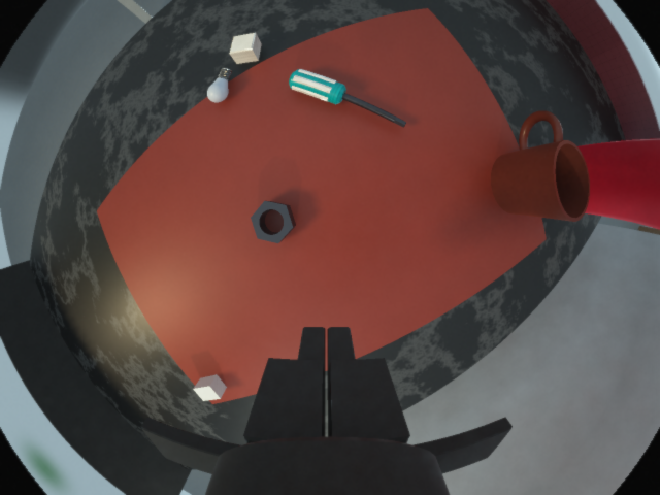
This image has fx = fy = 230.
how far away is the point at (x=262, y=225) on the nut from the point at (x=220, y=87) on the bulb 0.138 m
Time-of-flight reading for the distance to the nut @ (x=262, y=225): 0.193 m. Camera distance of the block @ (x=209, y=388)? 0.215 m
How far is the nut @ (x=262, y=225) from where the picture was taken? 0.193 m
